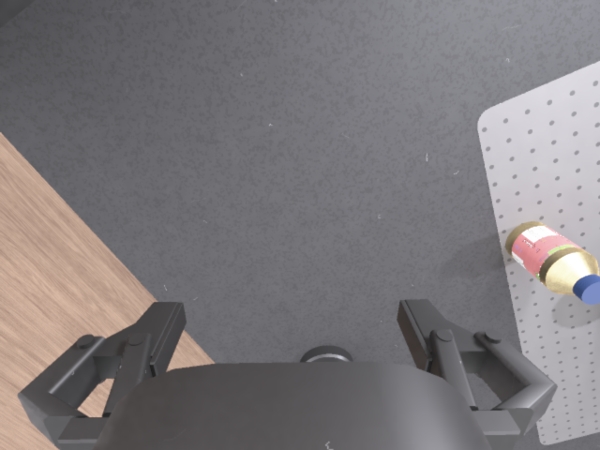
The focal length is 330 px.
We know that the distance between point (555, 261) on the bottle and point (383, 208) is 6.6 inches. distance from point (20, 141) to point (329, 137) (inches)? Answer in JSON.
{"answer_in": 12}
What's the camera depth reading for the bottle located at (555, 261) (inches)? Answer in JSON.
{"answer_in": 12.5}
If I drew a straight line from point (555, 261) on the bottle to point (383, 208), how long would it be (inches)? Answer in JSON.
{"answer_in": 6.6}
